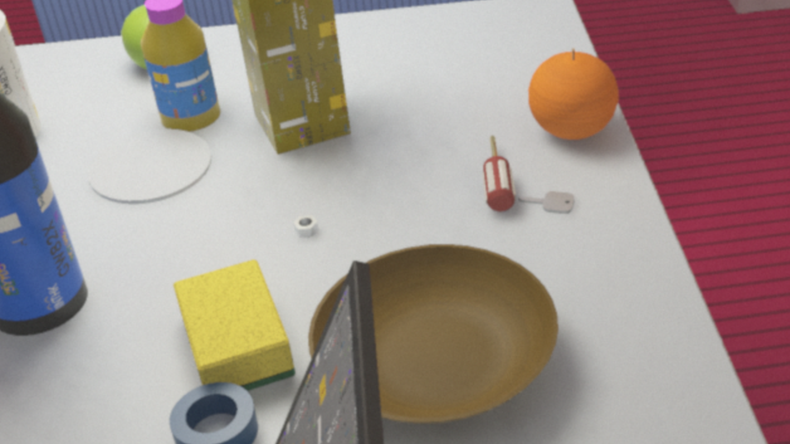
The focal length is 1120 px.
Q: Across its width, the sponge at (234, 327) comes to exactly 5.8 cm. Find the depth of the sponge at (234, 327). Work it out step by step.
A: Real size = 5.8 cm (your figure)
Endpoints: (190, 342), (278, 316)
Size in pixels = sqrt((278 - 190)**2 + (342 - 316)**2) = 92 px
Distance = focal length * real size / size in pixels = 1120 * 5.8 / 92 = 70.6 cm
